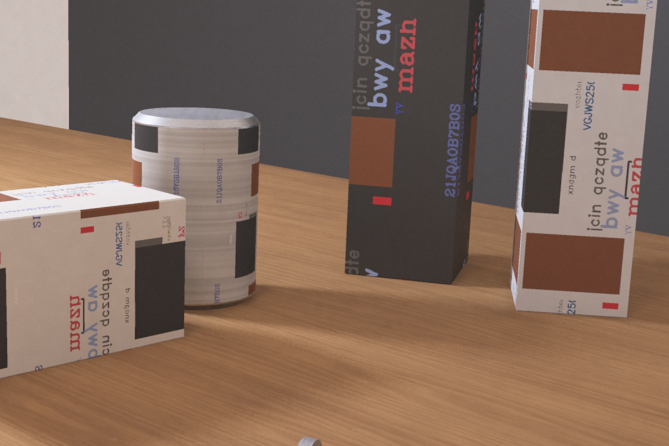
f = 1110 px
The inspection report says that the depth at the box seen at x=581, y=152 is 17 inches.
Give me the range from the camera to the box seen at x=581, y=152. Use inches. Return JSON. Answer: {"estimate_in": 17}
